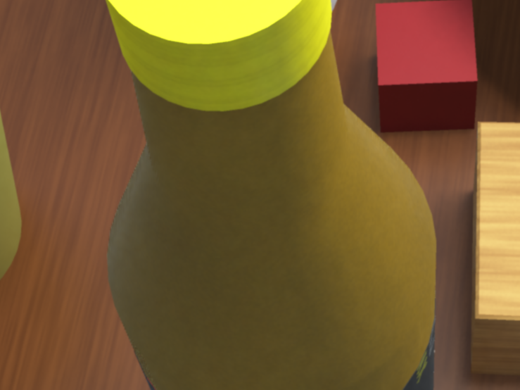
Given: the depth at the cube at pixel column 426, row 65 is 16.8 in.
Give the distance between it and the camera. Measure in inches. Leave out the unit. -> 16.8
